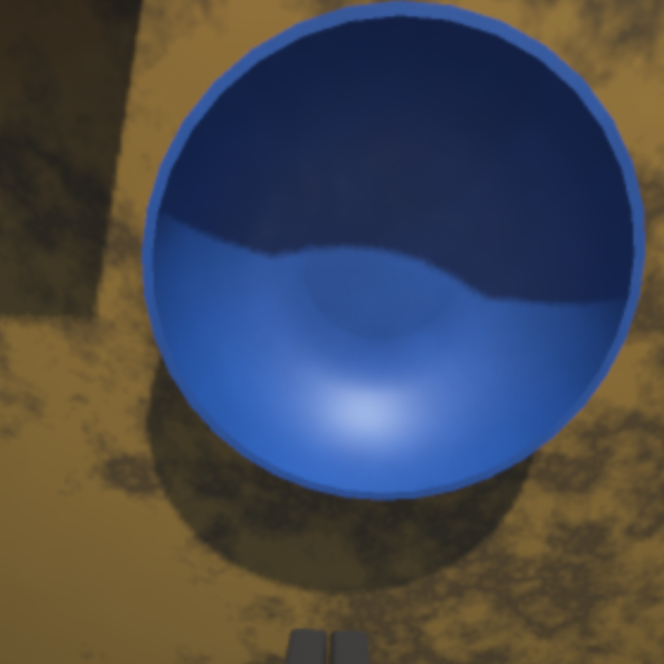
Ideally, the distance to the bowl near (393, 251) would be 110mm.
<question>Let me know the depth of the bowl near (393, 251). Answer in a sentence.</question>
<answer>Relative to the camera, the bowl near (393, 251) sits at a depth of 227mm.</answer>
